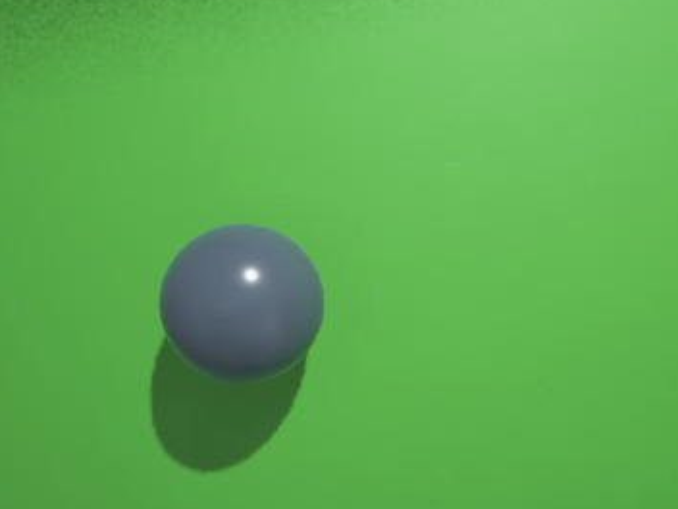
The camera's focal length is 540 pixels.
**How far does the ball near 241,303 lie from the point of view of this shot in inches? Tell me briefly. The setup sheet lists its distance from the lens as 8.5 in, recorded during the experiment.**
That's 8.5 in.

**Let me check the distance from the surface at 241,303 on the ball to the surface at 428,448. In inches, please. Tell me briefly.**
5.5 in

